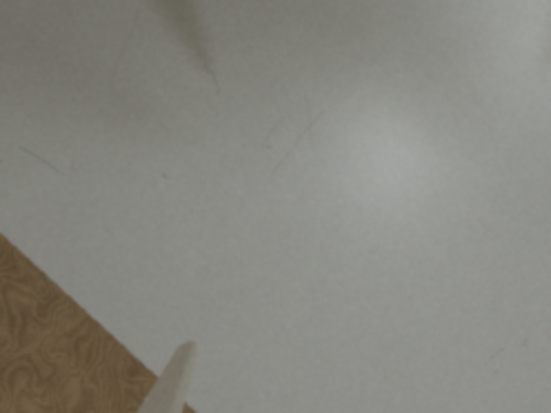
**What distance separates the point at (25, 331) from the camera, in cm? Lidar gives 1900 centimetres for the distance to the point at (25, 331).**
I think there's been a mix-up: it looks like 59.3 centimetres, not 1900 centimetres.

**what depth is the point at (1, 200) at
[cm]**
The depth is 21.1 centimetres.

